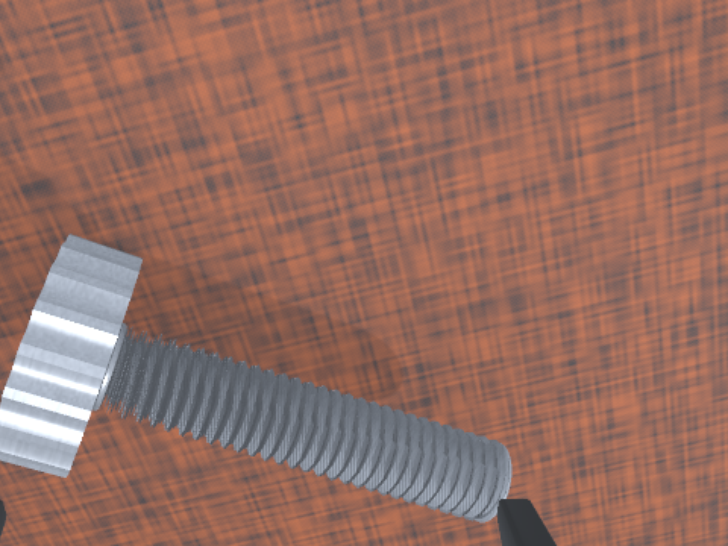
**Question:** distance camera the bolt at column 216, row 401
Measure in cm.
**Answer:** 16.6 cm

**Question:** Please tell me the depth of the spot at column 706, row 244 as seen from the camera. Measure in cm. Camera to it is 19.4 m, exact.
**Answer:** It looks closer to 19.4 cm, so I'd double-check that 19.4 m.

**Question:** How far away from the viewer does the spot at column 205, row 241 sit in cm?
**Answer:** 18.1 cm

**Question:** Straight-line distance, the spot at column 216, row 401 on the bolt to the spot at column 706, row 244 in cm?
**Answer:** 12.1 cm

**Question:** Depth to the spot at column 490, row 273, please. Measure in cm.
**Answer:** 19.2 cm

